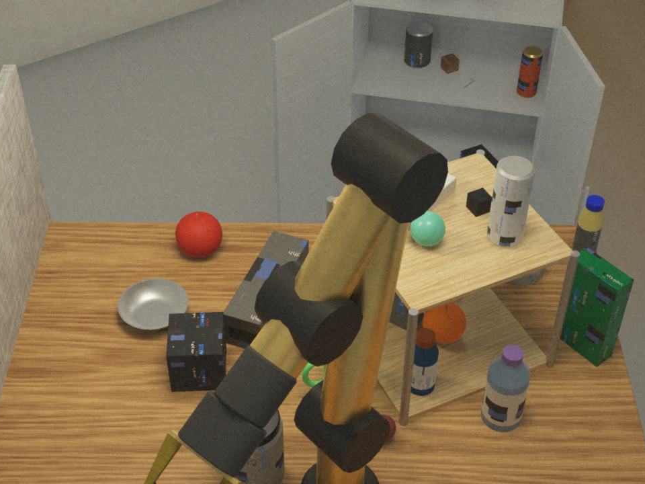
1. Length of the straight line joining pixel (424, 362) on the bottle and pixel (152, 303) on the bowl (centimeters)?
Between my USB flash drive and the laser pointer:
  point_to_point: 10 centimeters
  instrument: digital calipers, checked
I'd say 49 centimeters.
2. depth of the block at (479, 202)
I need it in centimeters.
It's roughly 158 centimeters from the lens.
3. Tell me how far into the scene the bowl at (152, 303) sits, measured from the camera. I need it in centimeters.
Close to 180 centimeters.
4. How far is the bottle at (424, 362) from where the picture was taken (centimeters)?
Somewhere near 160 centimeters.
